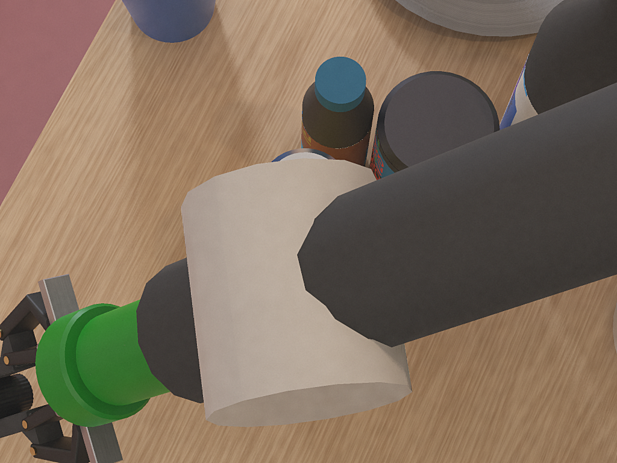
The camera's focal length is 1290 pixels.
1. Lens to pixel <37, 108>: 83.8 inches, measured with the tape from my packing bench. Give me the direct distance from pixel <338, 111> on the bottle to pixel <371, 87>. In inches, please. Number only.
6.7
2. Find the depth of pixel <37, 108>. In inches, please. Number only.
83.8
